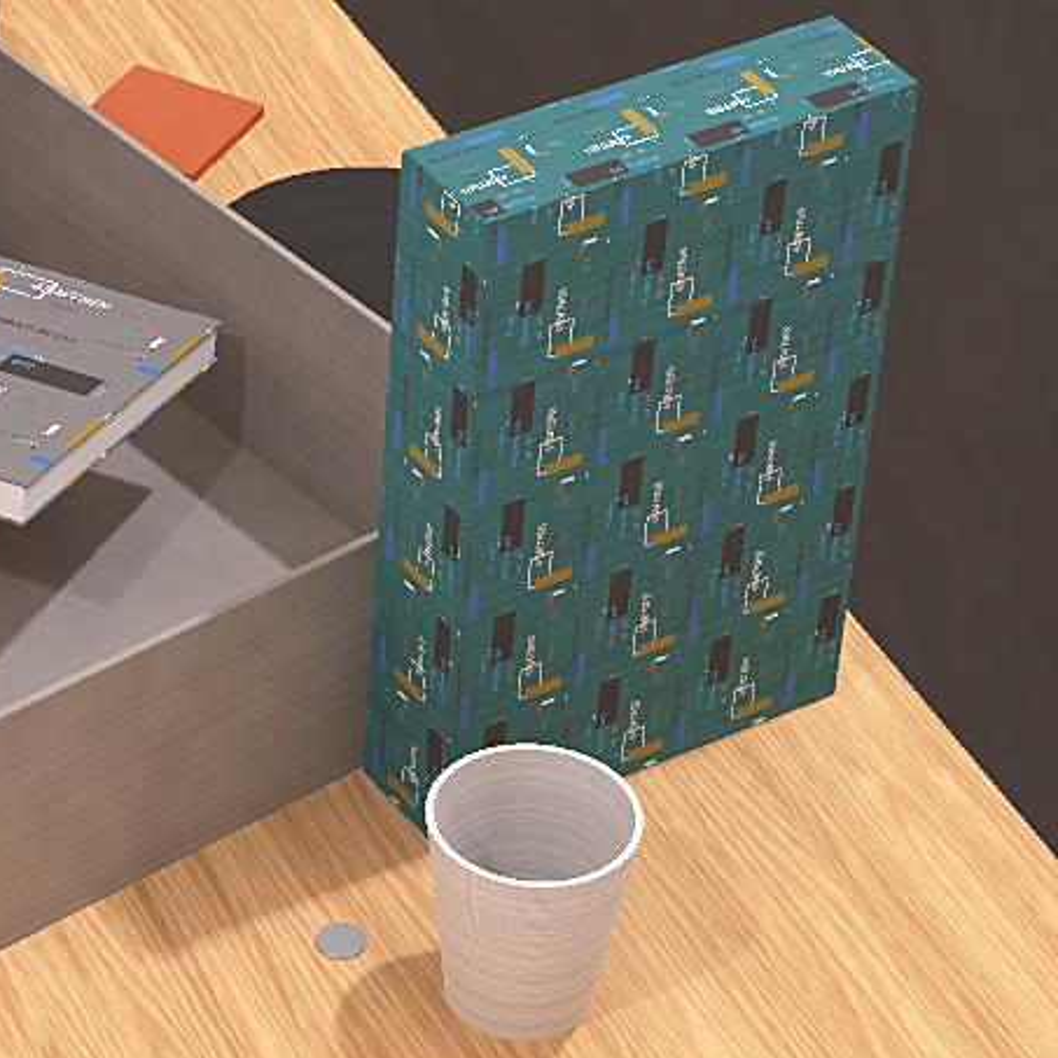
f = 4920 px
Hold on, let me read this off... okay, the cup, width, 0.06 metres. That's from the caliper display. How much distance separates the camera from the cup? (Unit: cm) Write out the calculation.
True span = 6.0 cm (from the question)
Endpoints: (432, 863), (615, 918)
Apparent span = sqrt((615 - 432)^2 + (918 - 863)^2) = 191 px
Depth = focal length * true span / apparent span = 4920 * 6.0 / 191 = 154.6 cm
